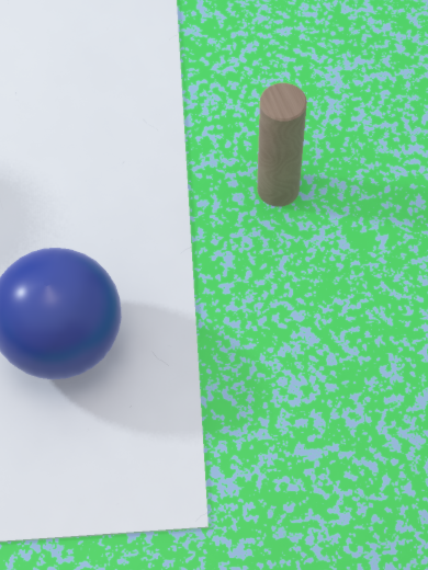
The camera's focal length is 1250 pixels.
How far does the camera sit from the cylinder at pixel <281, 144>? 64.7 cm
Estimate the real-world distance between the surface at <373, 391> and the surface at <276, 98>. 16.1 cm
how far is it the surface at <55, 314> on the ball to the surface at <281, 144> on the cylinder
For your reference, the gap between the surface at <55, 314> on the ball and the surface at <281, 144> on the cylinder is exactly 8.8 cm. 8.8 cm
